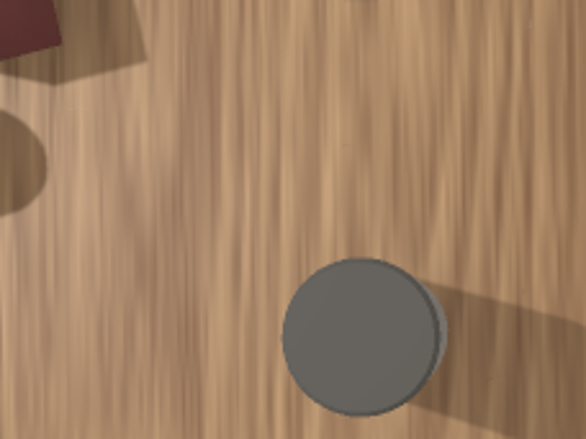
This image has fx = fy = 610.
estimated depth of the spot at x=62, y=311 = 0.24 m
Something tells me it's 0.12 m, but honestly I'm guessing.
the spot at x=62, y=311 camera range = 0.24 m
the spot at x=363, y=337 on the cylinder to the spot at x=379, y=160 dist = 0.08 m
